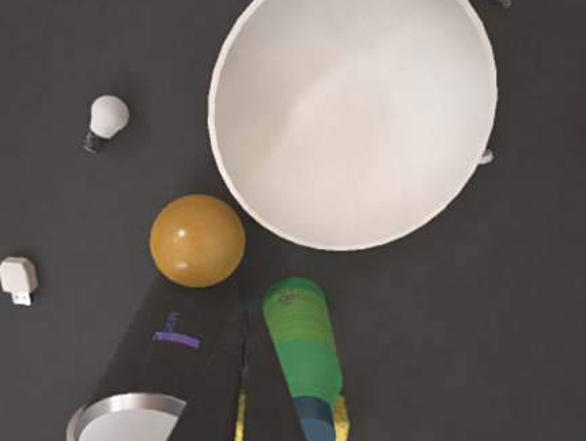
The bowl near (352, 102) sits 22 cm from the camera.
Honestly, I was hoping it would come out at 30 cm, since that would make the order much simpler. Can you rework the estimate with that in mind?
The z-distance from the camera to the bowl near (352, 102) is 22 cm.
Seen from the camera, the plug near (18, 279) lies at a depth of 25 cm.
